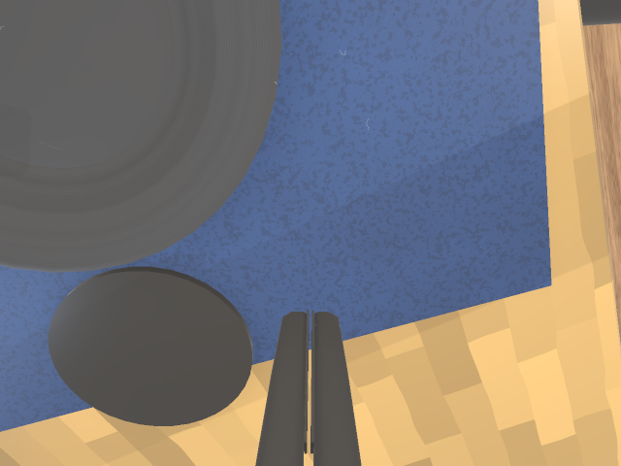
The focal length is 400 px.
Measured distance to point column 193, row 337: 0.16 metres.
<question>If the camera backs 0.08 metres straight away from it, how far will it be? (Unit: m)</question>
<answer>0.24</answer>
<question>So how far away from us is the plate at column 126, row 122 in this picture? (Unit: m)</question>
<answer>0.124</answer>
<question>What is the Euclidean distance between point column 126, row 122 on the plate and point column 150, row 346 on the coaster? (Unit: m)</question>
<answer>0.087</answer>
